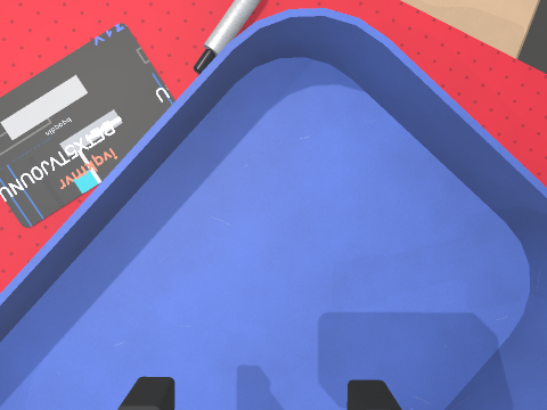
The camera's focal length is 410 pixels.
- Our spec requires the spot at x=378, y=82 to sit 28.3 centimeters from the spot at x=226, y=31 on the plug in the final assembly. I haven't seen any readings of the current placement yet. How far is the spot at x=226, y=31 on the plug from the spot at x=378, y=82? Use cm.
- Approximately 6.7 cm
